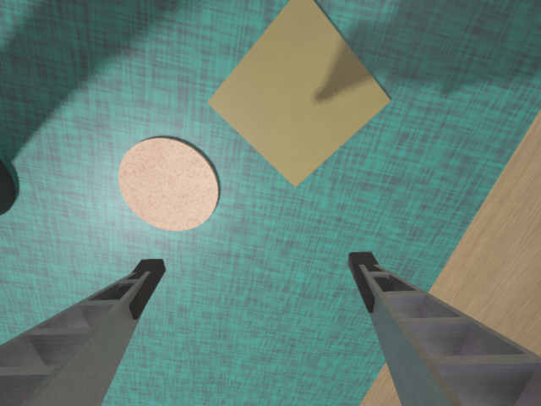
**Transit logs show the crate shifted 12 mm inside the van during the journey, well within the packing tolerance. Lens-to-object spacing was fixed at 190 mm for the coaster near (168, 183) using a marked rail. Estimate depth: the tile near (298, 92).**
163 mm

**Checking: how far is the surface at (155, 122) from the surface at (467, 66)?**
204 mm

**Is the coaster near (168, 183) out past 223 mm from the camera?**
no

